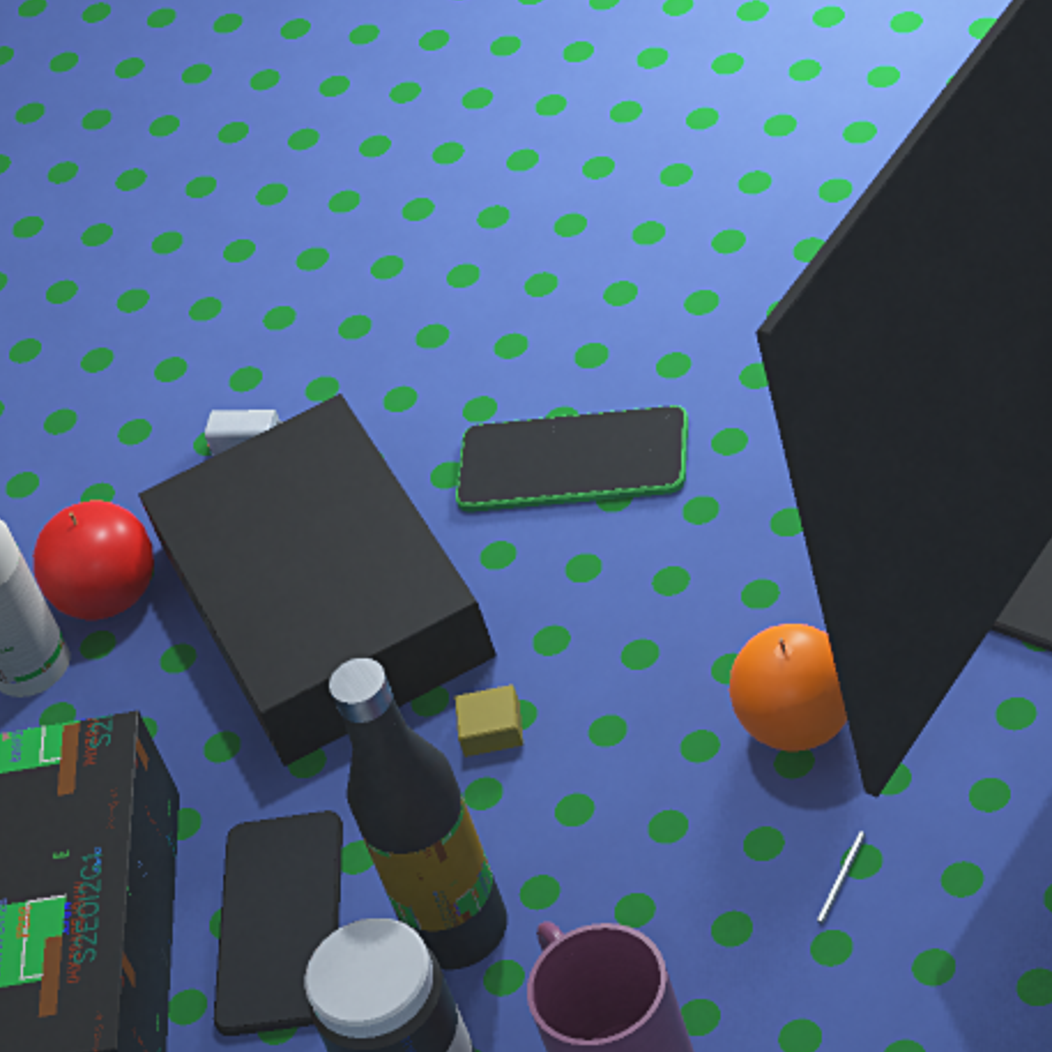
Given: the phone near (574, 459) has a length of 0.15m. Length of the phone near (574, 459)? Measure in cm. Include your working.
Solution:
True span ≈ 15.0 cm (as stated)
So the length is 15.0 cm.
